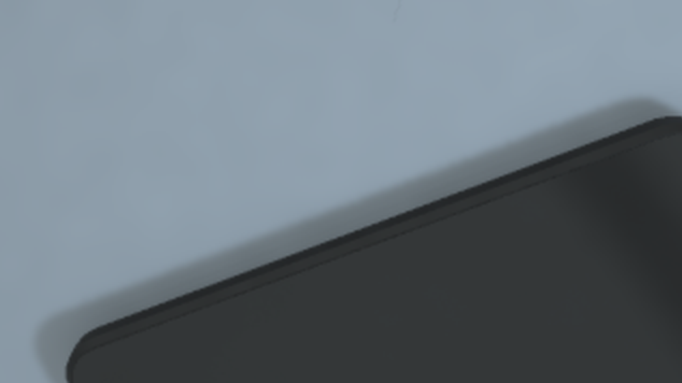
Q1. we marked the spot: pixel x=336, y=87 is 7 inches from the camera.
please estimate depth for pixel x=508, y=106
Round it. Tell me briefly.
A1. Depth: 7 inches.

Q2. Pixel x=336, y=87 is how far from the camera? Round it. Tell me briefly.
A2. That's given as 7 inches.

